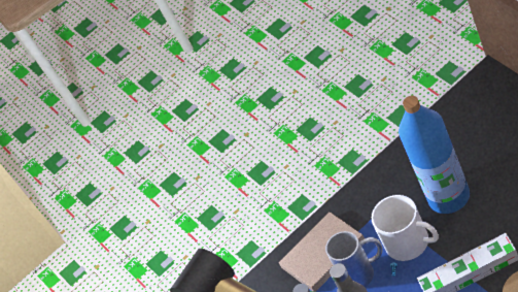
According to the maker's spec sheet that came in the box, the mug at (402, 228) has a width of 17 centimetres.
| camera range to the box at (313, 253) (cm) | 379 |
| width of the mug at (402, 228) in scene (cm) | 17 |
